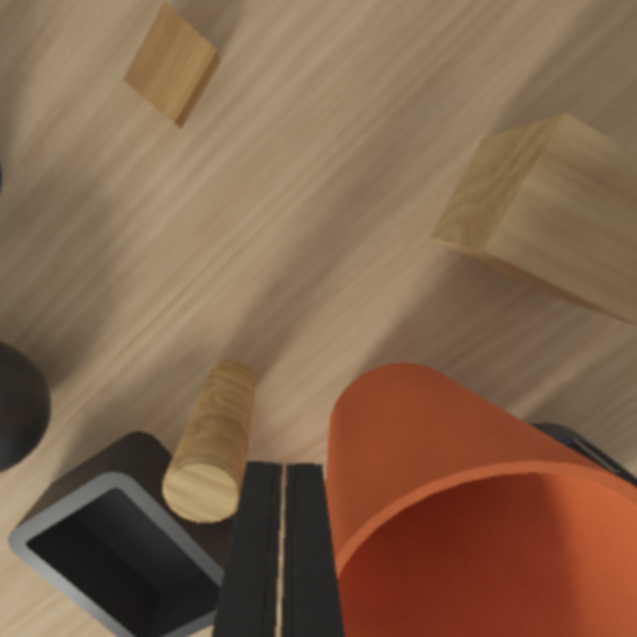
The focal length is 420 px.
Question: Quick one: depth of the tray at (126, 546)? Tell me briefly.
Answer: Around 199 mm.

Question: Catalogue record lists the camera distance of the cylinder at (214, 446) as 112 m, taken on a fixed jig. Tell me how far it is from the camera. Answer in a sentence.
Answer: I think there's been a mix-up: it looks like 112 mm, not 112 m.

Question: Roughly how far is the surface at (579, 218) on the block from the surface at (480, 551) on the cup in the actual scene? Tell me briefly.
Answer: Roughly 122 mm.

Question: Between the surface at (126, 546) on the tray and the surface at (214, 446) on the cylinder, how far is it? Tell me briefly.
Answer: roughly 142 mm

